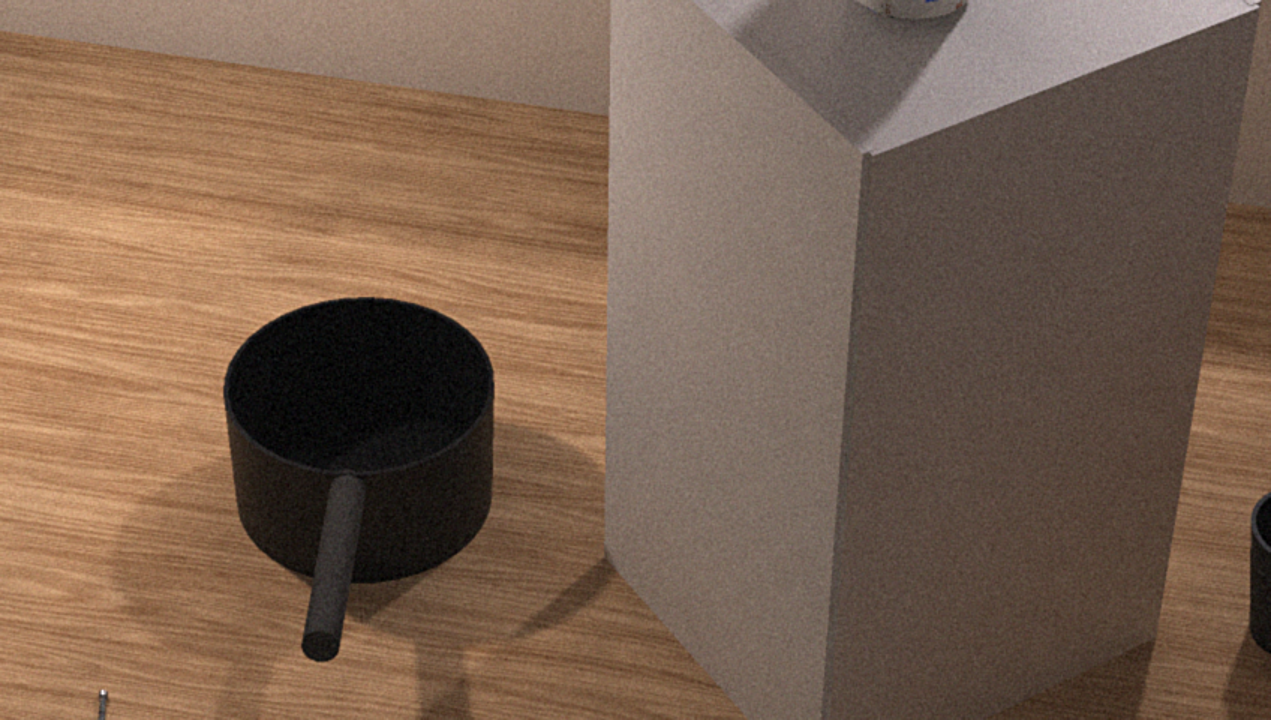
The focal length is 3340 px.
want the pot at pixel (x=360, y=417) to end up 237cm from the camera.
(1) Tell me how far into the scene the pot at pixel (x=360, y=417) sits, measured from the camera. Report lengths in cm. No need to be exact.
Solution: 221cm
